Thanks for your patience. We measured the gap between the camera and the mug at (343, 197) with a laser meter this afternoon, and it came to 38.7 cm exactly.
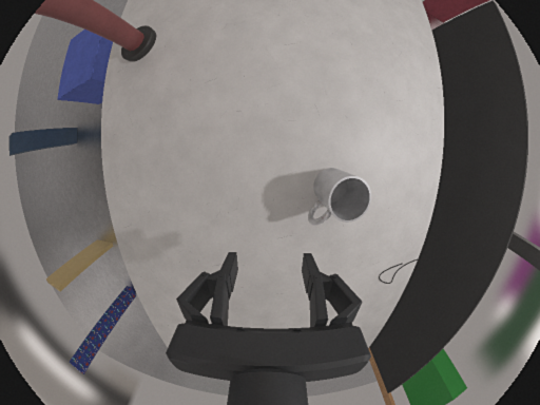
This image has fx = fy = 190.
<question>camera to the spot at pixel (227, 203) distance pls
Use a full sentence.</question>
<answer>The range from the camera to the spot at pixel (227, 203) is 40 cm.</answer>
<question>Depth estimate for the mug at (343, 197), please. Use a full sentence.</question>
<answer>The camera depth at the mug at (343, 197) is 38.7 cm.</answer>
